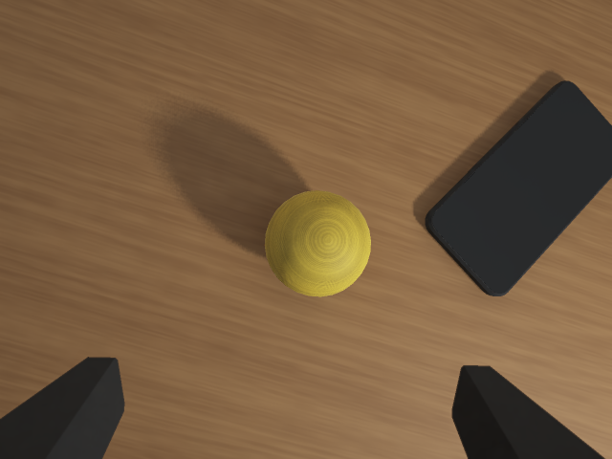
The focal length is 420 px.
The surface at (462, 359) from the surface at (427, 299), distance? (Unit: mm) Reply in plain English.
The vector from the surface at (462, 359) to the surface at (427, 299) has a length of 43 millimeters.

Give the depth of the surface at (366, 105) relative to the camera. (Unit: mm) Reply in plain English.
The camera sees the surface at (366, 105) at a depth of 269 millimeters.

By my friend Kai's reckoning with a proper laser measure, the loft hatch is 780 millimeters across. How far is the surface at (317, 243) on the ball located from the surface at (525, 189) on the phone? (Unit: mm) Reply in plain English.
In the real scene, the surface at (317, 243) on the ball and the surface at (525, 189) on the phone are separated by 157 millimeters, point to point.

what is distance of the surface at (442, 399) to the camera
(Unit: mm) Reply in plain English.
The distance between the lens and the surface at (442, 399) is 259 millimeters.

